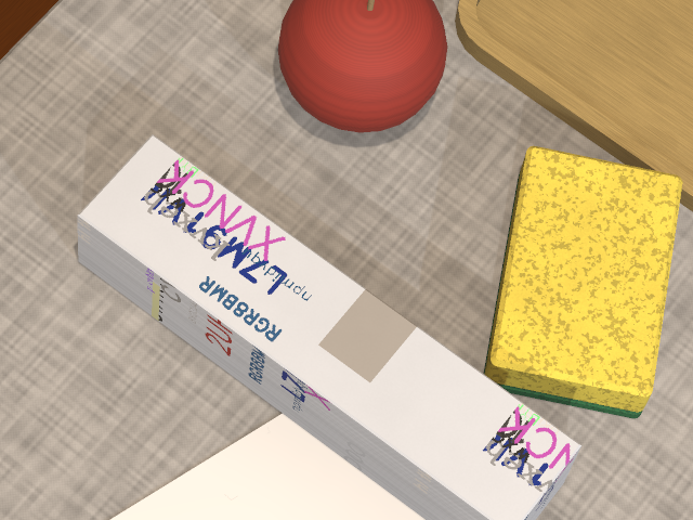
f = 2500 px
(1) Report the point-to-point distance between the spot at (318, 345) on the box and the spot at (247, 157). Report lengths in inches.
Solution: About 4.5 inches.
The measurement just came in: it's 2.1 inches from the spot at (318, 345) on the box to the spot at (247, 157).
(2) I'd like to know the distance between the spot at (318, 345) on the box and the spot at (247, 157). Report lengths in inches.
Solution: 2.1 inches.
